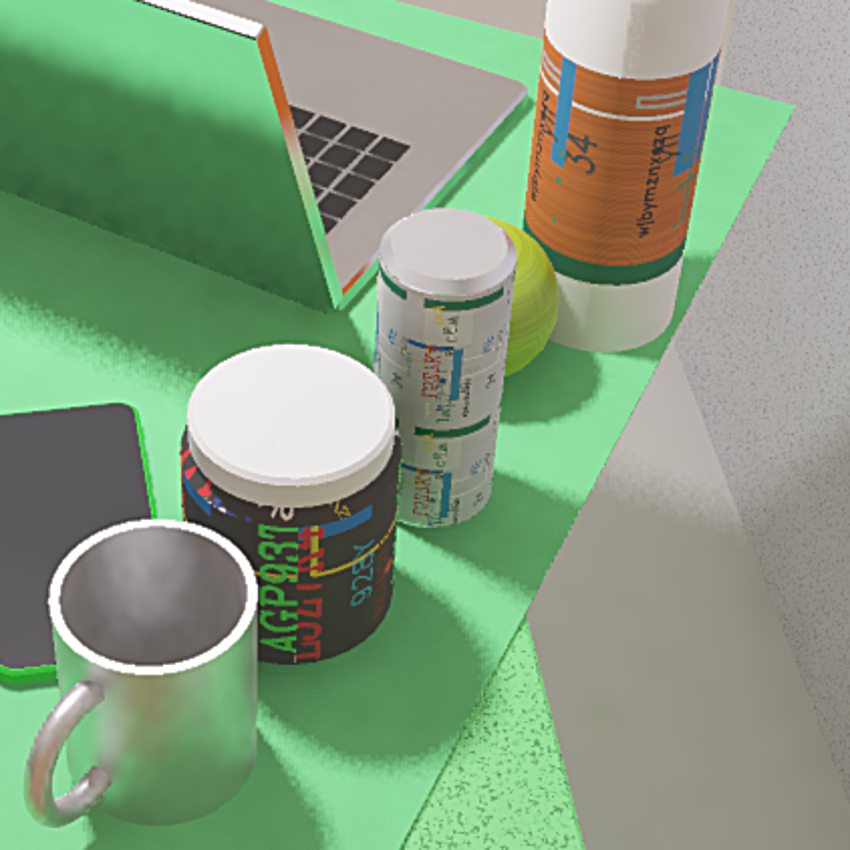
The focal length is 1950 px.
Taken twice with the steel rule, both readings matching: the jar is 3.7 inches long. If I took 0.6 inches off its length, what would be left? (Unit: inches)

3.1 inches

